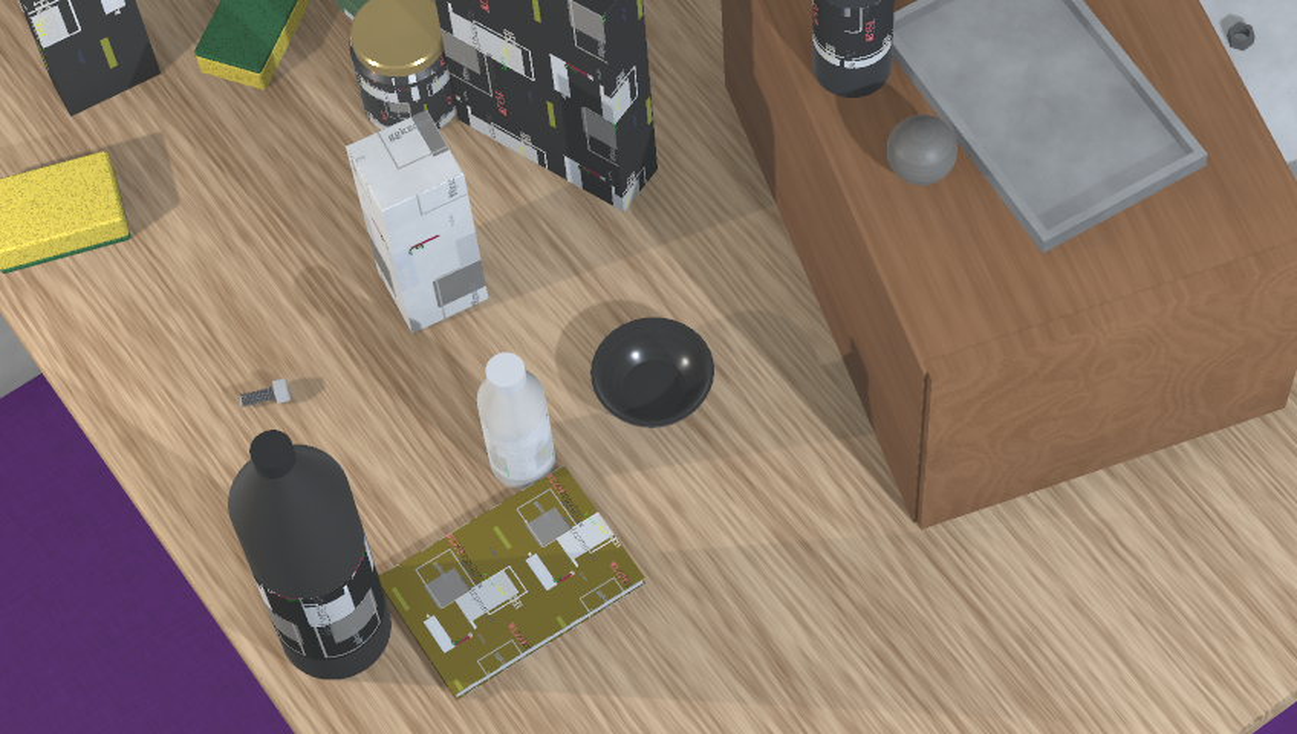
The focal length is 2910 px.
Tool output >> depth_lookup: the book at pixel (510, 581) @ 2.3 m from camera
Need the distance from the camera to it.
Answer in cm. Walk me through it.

Distance = 230.0 cm (from the question)
There's nothing to calculate: the depth is 230.0 cm.
